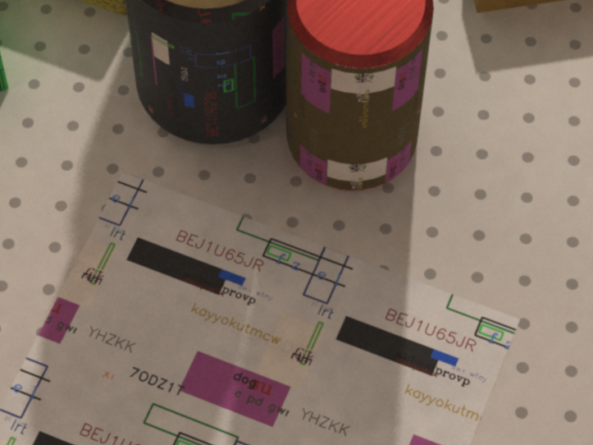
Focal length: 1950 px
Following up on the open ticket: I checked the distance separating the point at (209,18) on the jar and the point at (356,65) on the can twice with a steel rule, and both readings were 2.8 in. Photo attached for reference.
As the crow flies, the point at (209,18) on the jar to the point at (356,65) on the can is 2.8 in.
